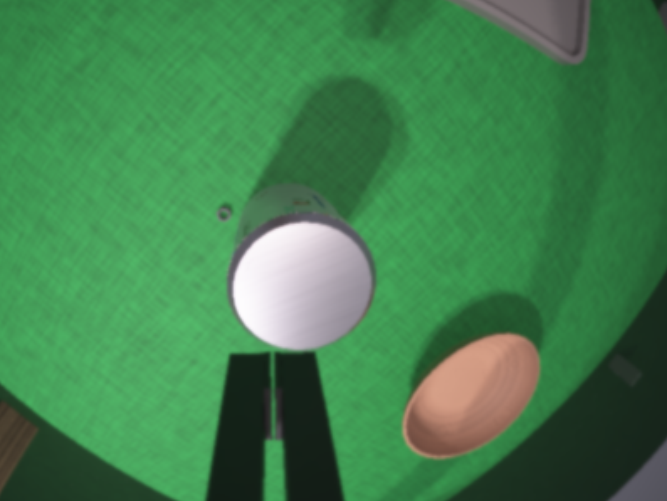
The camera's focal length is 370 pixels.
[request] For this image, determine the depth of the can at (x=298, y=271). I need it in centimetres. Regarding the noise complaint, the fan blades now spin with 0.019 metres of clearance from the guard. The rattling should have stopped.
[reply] 17.1
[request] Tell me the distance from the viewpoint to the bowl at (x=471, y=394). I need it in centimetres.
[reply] 36.6
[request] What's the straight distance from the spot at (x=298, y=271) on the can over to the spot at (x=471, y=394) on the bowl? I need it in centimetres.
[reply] 29.7
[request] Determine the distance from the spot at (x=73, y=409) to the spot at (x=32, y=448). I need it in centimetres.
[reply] 152
